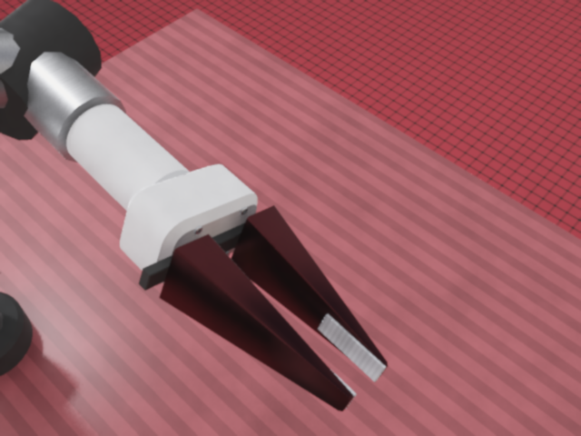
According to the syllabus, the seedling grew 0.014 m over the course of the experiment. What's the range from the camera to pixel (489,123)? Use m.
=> ~2.107 m
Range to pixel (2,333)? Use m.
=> ~0.575 m
